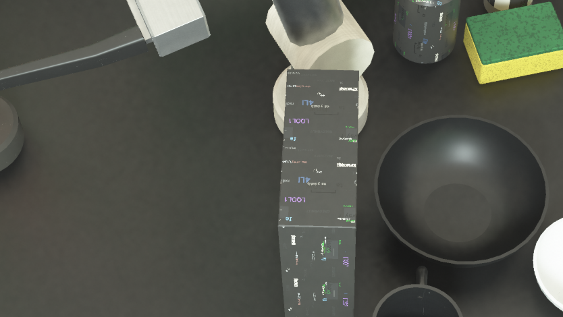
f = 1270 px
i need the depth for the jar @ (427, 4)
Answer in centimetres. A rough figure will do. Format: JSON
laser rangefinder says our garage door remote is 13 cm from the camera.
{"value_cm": 121}
